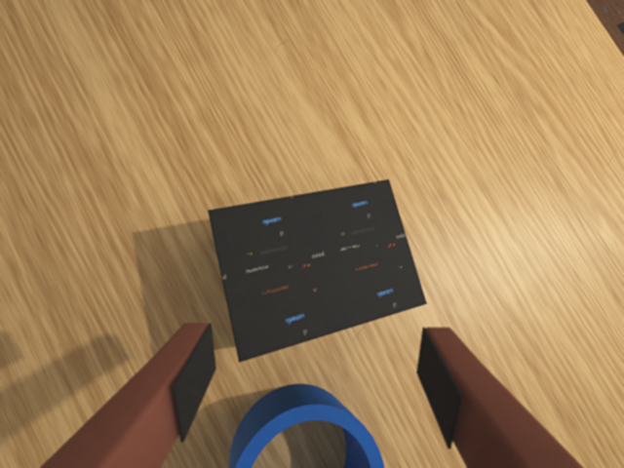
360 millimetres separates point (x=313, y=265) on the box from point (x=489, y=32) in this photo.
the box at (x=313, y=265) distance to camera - 178 millimetres
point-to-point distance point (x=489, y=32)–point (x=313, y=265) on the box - 360 millimetres
